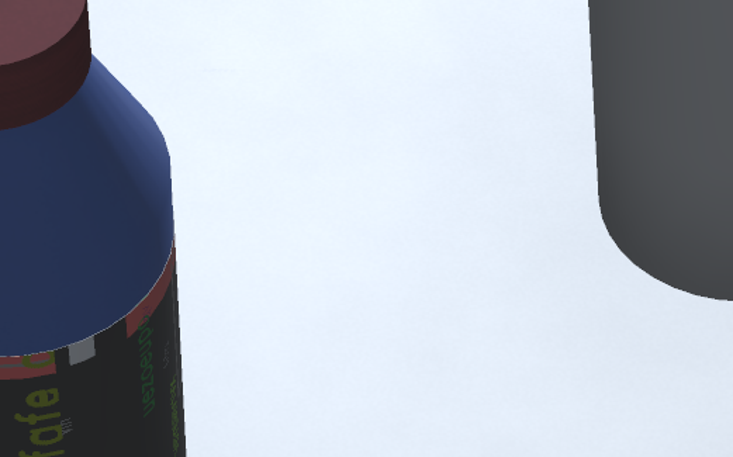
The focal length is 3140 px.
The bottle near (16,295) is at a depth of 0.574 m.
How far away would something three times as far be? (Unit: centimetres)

172.2cm.

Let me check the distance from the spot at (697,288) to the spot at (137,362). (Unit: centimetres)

16.5cm.

